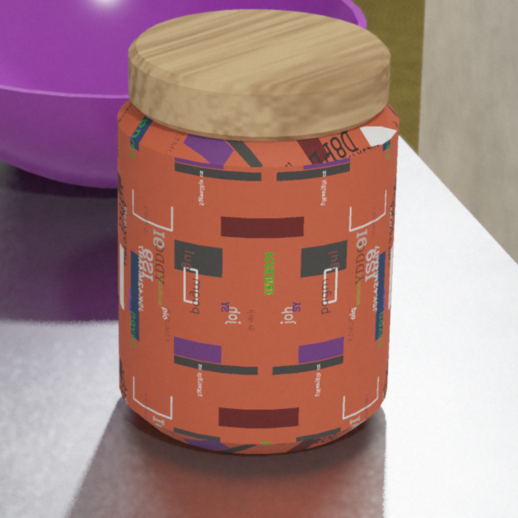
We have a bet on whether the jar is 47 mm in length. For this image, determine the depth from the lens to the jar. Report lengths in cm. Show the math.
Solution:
Actual span: about 12.0 cm
Edge pixels: (258, 9), (258, 453)
Apparent span = 453 - 9 = 444 px
Focal length: about 2350 px
Depth = focal length * actual span / apparent span = 2350 * 12.0 / 444 = 63.5 cm
